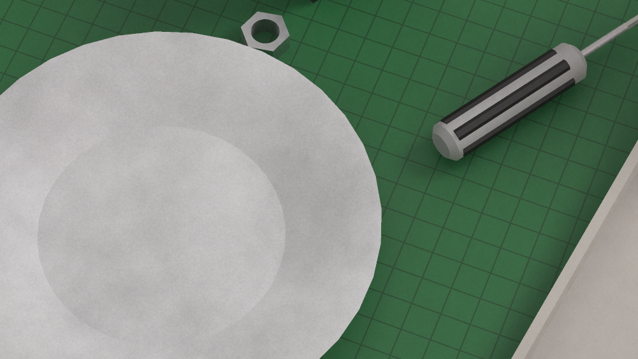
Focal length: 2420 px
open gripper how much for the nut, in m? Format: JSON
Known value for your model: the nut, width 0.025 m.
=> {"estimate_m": 0.025}
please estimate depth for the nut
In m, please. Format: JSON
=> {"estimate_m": 1.27}
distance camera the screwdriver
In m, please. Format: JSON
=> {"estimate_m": 1.224}
